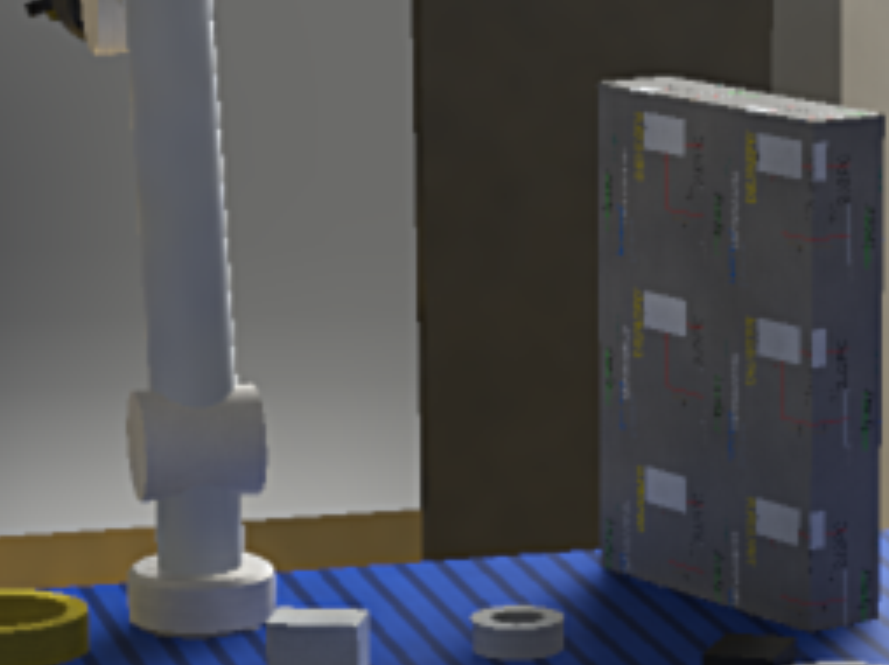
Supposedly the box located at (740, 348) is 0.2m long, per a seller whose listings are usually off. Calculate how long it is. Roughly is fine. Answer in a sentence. Along its longest axis, the box located at (740, 348) measures 0.3m.
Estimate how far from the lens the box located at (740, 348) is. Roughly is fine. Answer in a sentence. The camera sees the box located at (740, 348) at a depth of 2.6m.
